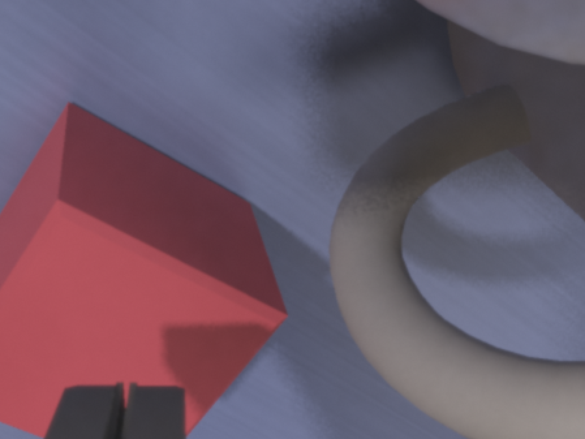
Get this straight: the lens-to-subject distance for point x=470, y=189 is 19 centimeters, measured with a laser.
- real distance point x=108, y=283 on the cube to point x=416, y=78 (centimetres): 8
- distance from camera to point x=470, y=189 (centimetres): 19
